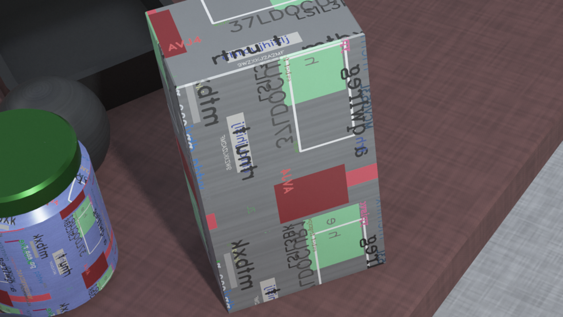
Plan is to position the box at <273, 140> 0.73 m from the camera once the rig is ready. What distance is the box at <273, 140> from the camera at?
0.604 m

